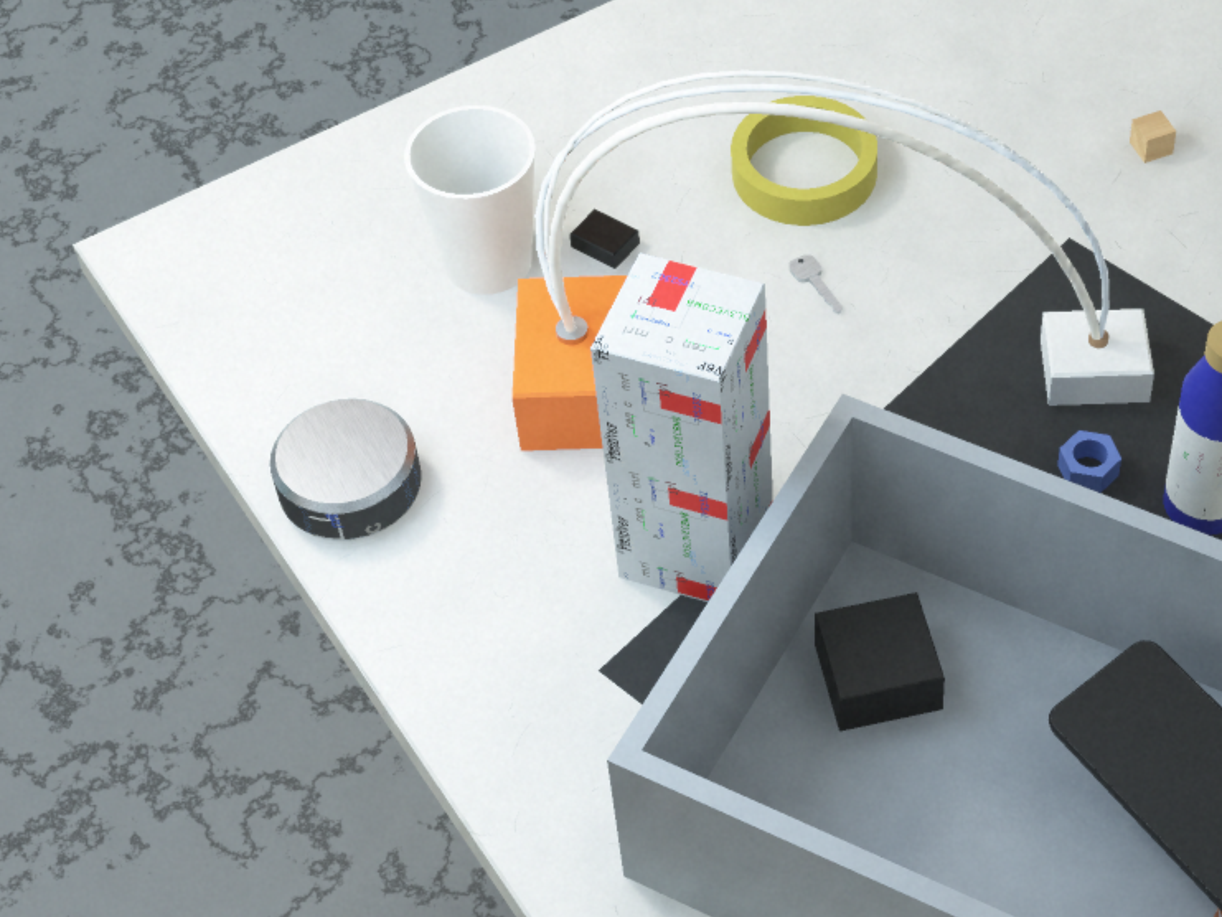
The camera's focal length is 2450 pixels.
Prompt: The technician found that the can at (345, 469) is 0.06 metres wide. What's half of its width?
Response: 0.03 metres

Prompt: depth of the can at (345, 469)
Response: 1.02 metres

